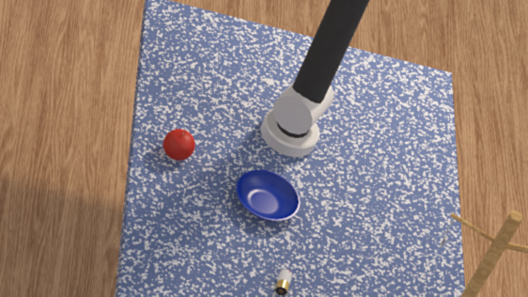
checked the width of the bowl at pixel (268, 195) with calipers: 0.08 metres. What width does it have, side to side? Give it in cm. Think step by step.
True size ~ 8.0 cm (as stated)
No estimate is needed, so the answer is 8.0 cm.
